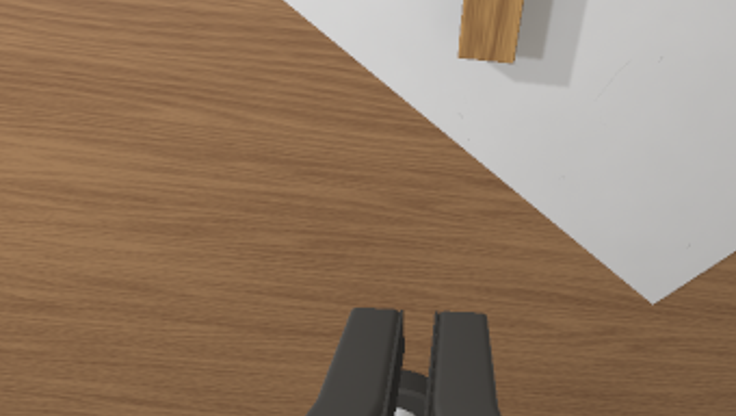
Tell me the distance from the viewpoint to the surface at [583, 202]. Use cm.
42.3 cm
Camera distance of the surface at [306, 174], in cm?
44.4 cm
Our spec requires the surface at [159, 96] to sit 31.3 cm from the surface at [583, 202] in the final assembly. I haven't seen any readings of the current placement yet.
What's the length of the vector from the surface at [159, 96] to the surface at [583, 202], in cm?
28.5 cm
